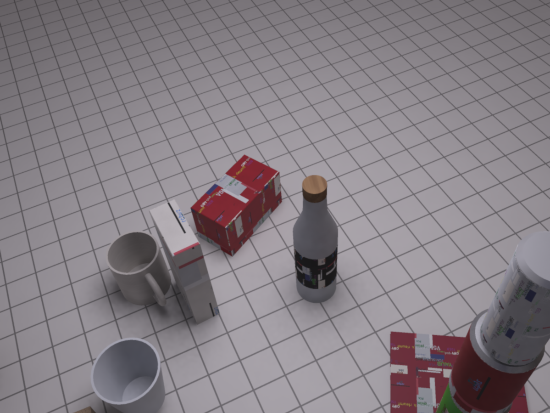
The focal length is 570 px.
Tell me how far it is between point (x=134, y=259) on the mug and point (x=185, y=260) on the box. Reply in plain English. A string stretched from point (x=134, y=259) on the mug to point (x=185, y=260) on the box would measure 20.3 centimeters.
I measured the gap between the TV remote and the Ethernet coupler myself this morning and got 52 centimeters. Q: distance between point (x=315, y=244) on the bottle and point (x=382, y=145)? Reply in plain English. Measured in 3D, the distance from point (x=315, y=244) on the bottle to point (x=382, y=145) is 37.3 centimeters.
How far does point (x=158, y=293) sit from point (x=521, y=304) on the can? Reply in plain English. Straight-line distance, point (x=521, y=304) on the can to point (x=158, y=293): 50.6 centimeters.
